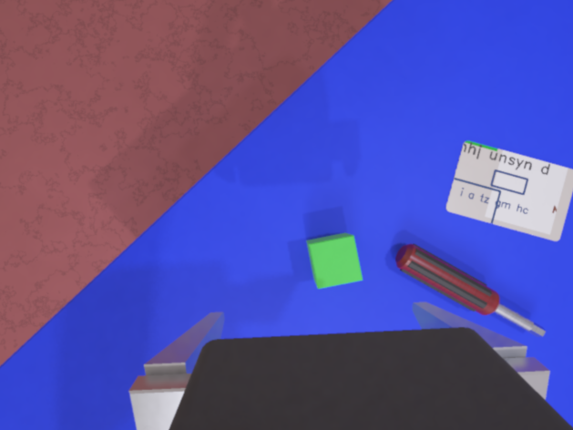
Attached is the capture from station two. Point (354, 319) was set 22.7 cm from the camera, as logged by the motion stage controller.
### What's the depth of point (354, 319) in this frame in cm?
22.7

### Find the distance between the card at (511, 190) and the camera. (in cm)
22.6

